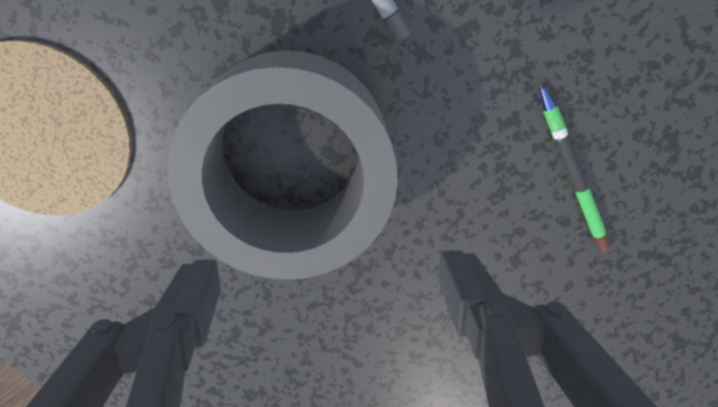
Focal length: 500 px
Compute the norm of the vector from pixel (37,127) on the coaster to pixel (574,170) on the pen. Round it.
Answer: 29 cm.
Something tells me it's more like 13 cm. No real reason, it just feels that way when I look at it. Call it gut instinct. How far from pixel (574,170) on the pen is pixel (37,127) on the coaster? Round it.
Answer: 29 cm.
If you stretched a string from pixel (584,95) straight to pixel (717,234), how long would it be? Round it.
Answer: 13 cm.
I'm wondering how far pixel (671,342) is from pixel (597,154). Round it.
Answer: 16 cm.
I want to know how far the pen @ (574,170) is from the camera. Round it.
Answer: 28 cm.
